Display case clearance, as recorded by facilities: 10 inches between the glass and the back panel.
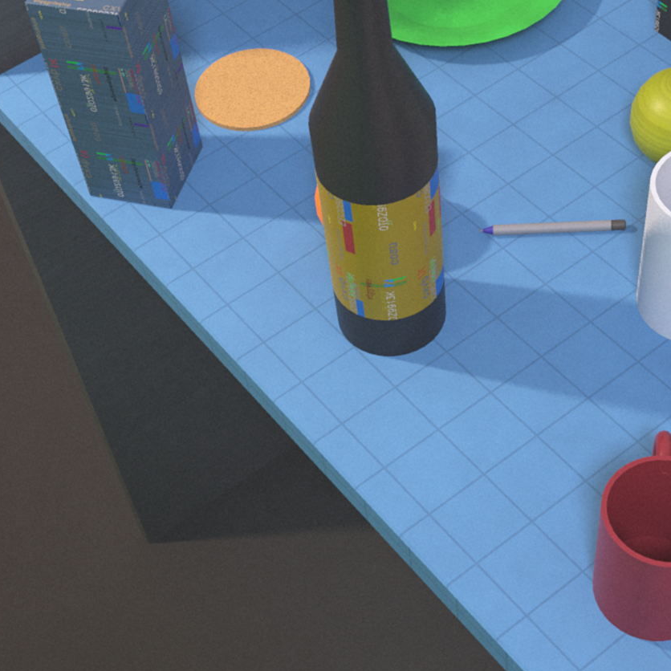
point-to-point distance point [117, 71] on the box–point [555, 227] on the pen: 13 inches.
